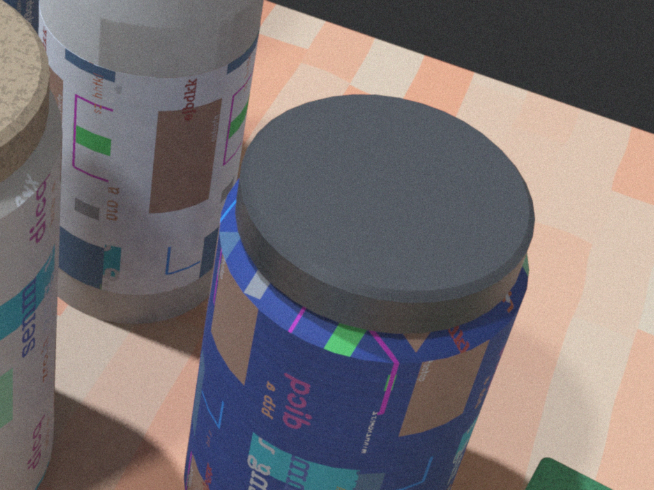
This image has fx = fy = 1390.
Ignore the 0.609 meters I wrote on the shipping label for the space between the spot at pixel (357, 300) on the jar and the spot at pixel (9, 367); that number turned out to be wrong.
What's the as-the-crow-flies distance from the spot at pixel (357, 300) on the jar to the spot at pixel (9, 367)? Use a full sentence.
The spot at pixel (357, 300) on the jar and the spot at pixel (9, 367) are 0.099 meters apart.

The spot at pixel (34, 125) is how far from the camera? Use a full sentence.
In camera coordinates, the spot at pixel (34, 125) has a depth of 0.321 meters.

